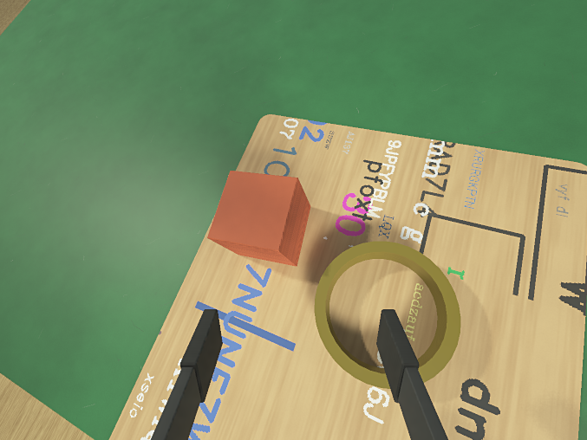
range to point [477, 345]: 0.18m.
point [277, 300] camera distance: 0.221m.
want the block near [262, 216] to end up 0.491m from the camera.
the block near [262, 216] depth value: 0.189m.
